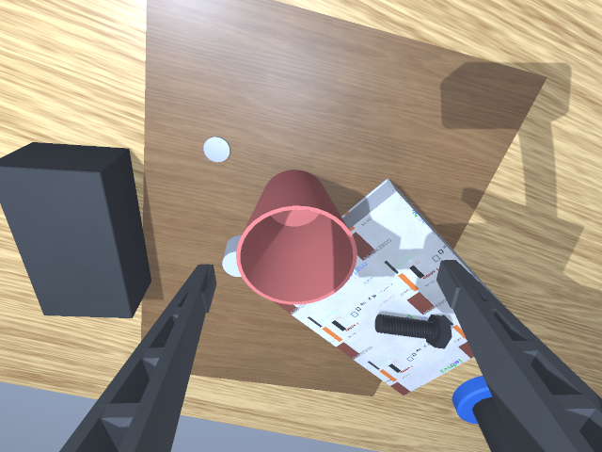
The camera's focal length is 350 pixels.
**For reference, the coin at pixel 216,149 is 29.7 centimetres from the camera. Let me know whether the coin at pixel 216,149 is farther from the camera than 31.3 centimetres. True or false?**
False.

